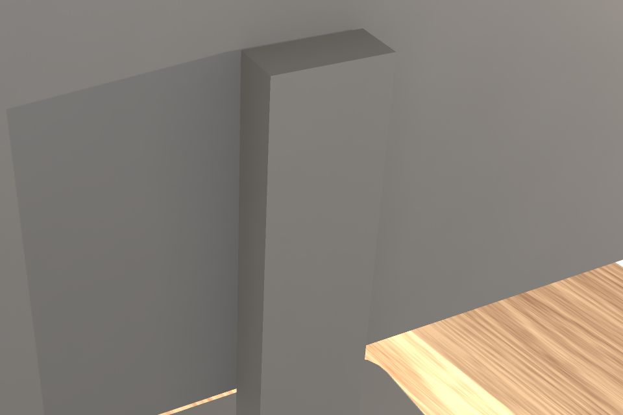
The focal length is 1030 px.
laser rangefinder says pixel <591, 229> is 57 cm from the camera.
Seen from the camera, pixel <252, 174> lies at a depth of 41 cm.
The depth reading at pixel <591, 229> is 57 cm.
